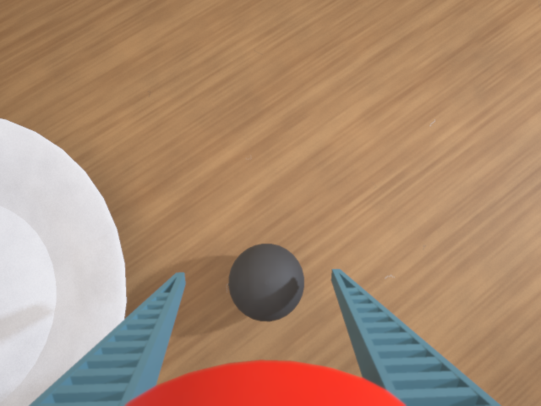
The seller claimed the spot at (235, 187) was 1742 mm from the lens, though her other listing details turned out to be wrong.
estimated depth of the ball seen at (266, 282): 152 mm
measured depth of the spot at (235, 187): 202 mm
